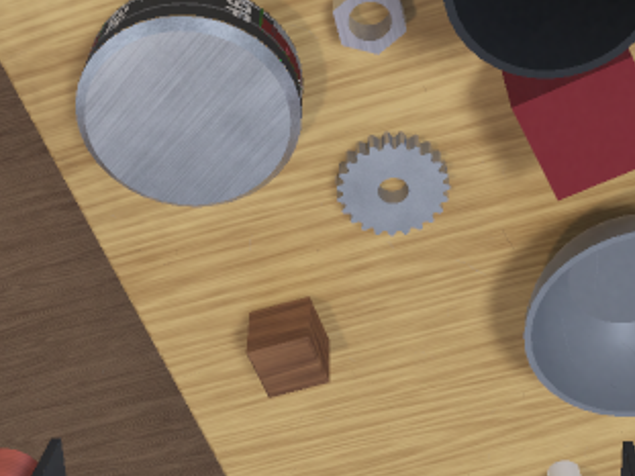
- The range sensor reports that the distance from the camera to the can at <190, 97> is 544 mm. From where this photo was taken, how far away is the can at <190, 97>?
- 544 mm
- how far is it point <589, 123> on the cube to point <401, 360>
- 230 mm
